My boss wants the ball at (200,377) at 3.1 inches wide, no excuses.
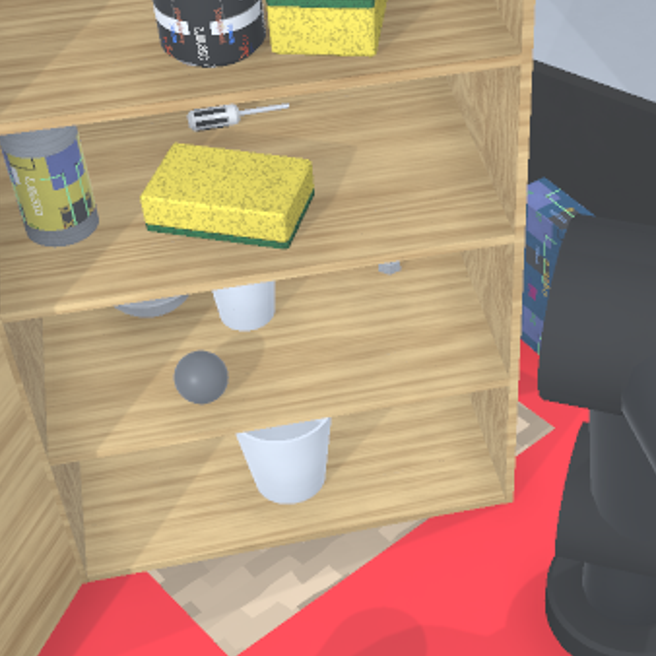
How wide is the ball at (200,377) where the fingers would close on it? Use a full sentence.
In reality, the ball at (200,377) is 1.6 inches wide.
